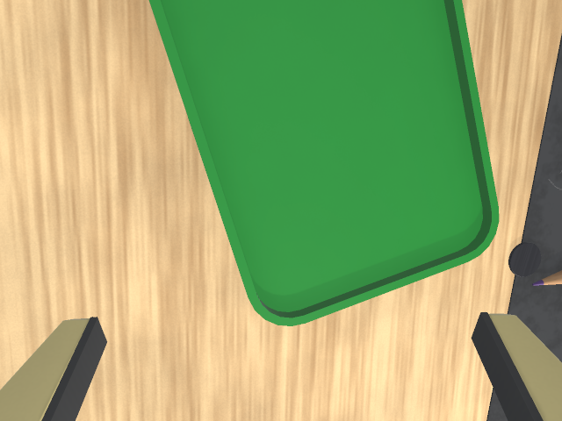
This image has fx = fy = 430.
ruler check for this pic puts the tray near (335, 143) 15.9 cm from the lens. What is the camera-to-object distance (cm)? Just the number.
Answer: 15.9
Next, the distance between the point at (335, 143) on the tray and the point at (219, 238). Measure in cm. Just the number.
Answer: 5.6
